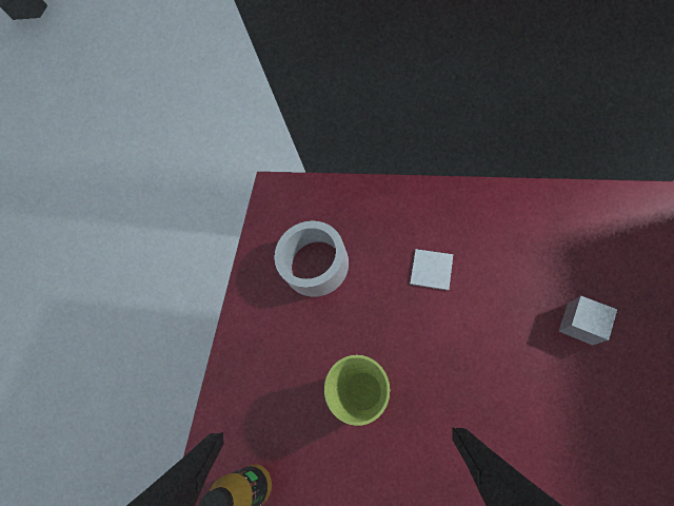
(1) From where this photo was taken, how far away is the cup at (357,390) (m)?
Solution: about 0.466 metres
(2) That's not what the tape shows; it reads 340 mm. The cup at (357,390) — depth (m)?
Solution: 0.34 metres
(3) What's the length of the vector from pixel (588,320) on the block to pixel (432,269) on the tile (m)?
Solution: about 0.138 metres
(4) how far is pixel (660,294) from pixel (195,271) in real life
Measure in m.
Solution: about 1.018 metres
